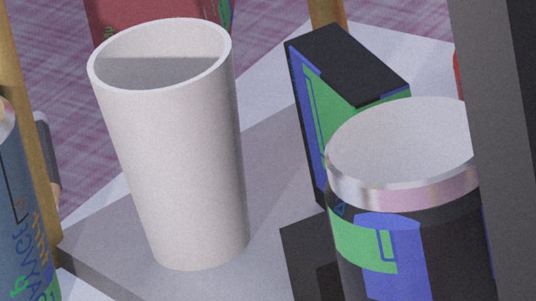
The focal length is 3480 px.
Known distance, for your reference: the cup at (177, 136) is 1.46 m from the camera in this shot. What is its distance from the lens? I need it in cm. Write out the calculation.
Depth ≈ 146.0 cm (from the question)
Answer: 146.0 cm
